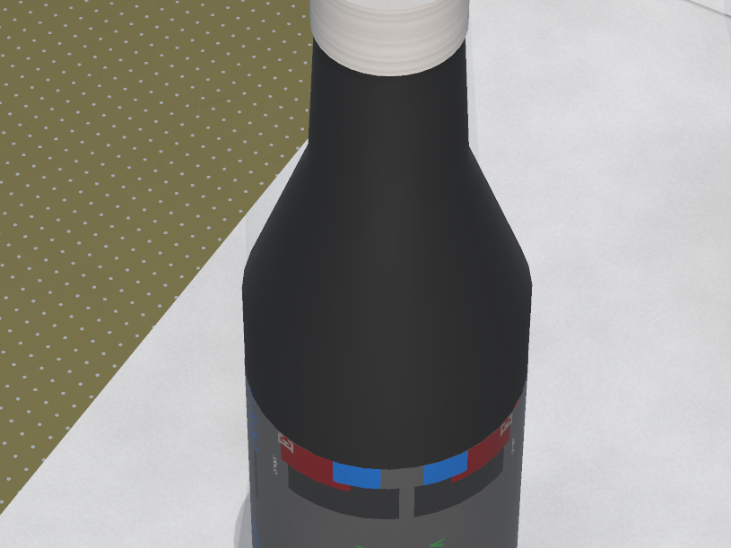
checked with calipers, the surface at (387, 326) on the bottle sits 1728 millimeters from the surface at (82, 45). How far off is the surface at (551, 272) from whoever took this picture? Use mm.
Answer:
The depth is 718 millimeters.
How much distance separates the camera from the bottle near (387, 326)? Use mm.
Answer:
It's 538 millimeters away.
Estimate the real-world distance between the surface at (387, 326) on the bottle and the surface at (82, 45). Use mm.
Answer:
It's 1728 millimeters, as stated.
